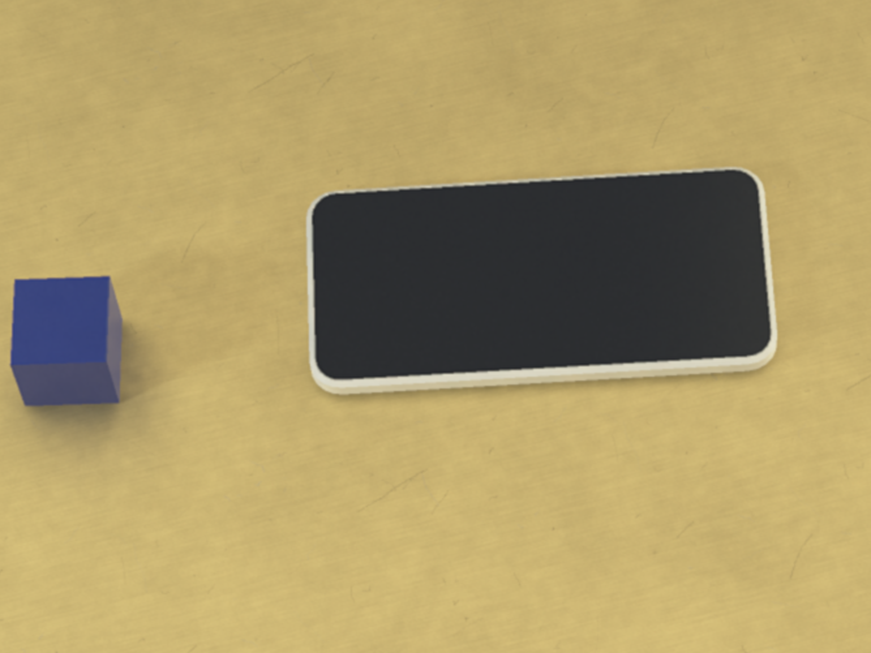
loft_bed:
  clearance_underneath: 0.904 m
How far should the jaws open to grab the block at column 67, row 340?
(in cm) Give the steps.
Depth: about 119.8 cm
Endpoints: (12, 341), (120, 341)
Apparent size = 120 - 12 = 108 px
Focal length: about 3640 px
Real size = depth * apparent size / focal length = 119.8 * 108 / 3640 = 3.6 cm
